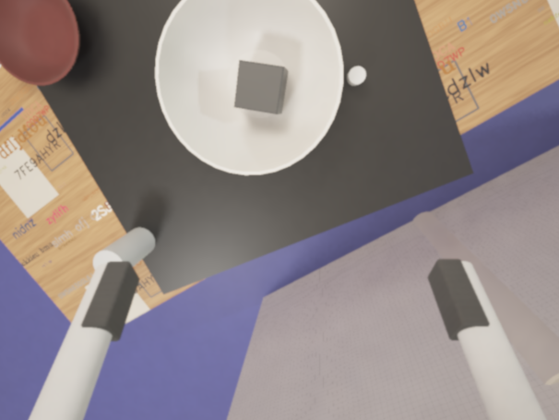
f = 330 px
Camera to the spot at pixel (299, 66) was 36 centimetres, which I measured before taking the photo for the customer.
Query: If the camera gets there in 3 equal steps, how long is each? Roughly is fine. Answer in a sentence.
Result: That comes to 12 centimetres.
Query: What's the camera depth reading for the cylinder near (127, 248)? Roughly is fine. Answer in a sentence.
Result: That's 40 centimetres.
